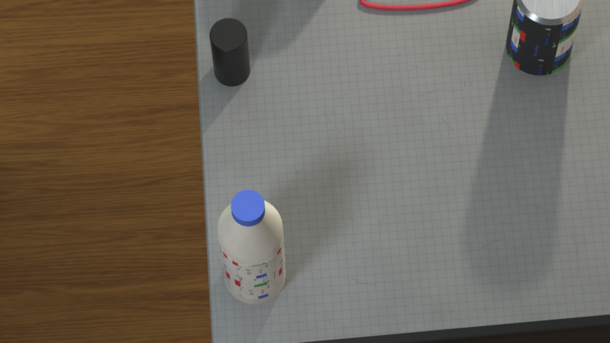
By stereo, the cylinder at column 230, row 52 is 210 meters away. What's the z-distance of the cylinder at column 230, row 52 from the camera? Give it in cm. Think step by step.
210 meters can't be right, so I'll go by the picture.
Physical span ≈ 3.6 cm
Edges: (211, 54), (248, 50)
Apparent span = √((248 − 211)² + (54 − 50)²) = 37 px
Focal length ≈ 2020 px
Depth = focal length × physical span / apparent span = 2020 × 3.6 / 37 = 196.5 cm
